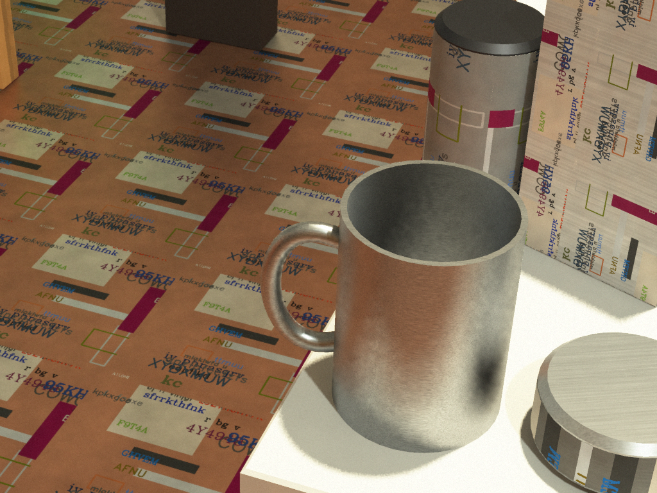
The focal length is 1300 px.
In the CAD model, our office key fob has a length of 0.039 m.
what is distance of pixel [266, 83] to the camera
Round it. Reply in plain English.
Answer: 2.59 m or so.
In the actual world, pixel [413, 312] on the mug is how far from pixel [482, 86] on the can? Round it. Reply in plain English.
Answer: Around 0.18 m.
